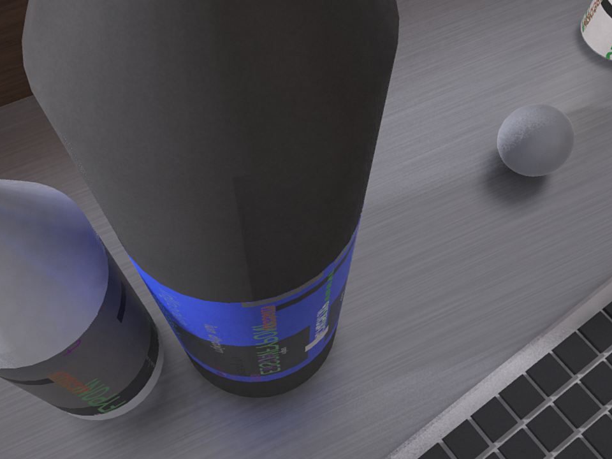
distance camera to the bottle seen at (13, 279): 197 millimeters
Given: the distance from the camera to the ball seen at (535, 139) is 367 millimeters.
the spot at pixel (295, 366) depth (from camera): 296 millimeters
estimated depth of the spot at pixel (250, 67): 117 millimeters
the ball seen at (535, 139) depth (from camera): 367 millimeters
